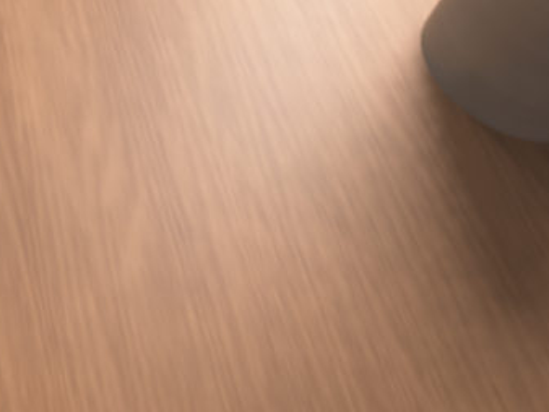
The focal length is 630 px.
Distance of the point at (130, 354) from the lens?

16.2 centimetres

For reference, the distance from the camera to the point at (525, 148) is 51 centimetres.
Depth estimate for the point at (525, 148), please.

51 centimetres

